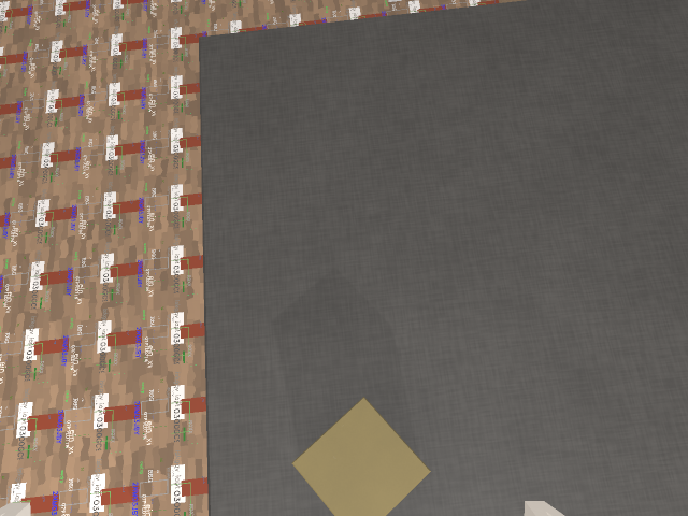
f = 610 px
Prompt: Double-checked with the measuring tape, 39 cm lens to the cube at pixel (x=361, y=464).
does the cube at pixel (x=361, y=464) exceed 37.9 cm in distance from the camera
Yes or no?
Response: yes

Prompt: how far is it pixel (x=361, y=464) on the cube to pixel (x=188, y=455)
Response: 119 cm

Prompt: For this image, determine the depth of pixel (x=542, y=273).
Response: That's 49.8 cm.

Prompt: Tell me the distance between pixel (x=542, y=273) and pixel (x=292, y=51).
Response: I get 31.3 cm.

